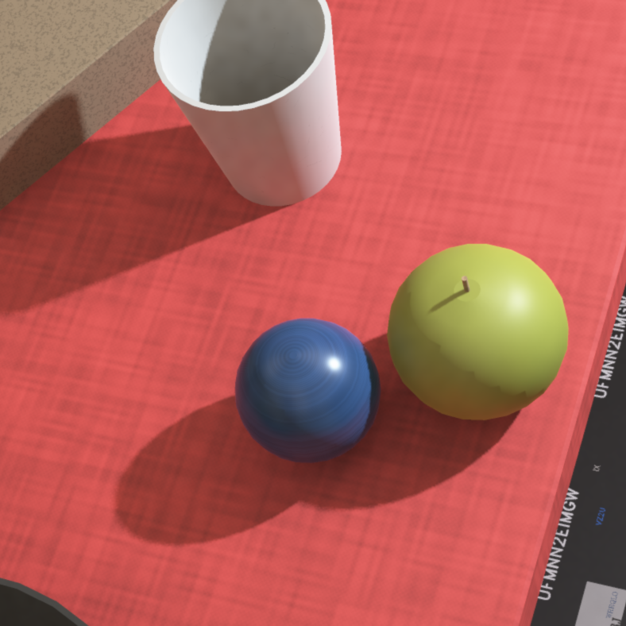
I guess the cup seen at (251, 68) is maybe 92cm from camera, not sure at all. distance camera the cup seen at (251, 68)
99.8cm.
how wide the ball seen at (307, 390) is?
6.6cm.
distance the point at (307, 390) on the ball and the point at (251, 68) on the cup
21.1cm.
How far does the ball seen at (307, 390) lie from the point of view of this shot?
86.3cm.
